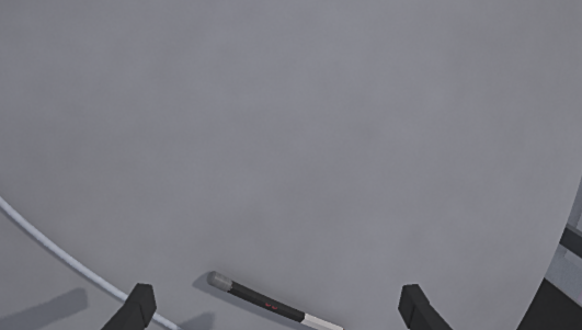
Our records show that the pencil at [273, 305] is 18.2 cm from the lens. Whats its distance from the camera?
18.2 cm
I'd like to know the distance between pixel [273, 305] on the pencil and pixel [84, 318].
Roughly 11.6 cm
